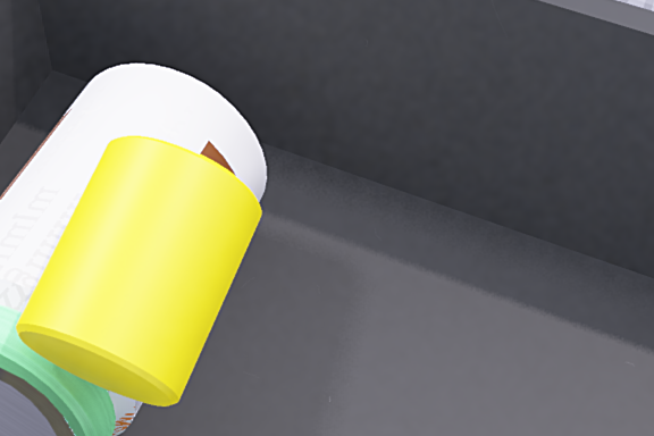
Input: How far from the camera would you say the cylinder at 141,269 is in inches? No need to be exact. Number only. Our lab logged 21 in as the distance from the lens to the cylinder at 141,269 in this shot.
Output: 21
